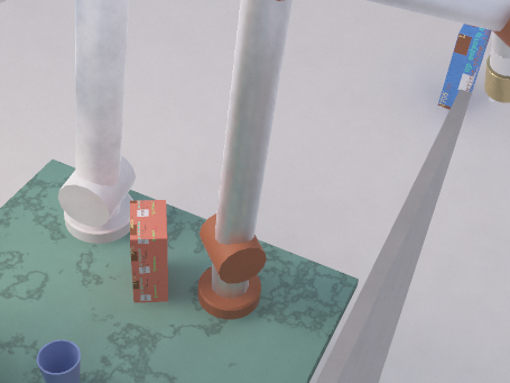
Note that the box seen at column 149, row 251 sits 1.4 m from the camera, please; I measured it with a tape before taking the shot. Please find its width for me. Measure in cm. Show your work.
Distance from the camera = 140.0 cm, as given
Endpoints: (130, 251), (167, 251)
Apparent size = 167 − 130 = 37 px
Focal length ≈ 790 px
Physical size = distance from the camera × apparent size ÷ focal length = 140.0 × 37 ÷ 790 = 6.6 cm
